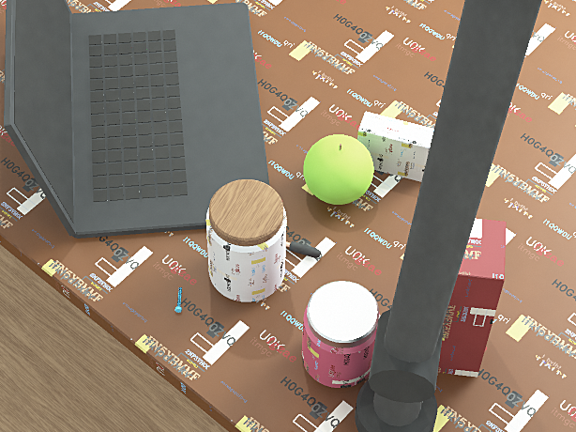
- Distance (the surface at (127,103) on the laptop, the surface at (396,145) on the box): 0.3 m
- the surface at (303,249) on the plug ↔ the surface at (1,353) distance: 1 m
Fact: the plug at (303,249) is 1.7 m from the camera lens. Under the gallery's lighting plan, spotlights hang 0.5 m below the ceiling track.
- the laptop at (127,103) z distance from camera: 1.8 m
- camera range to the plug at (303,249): 1.7 m
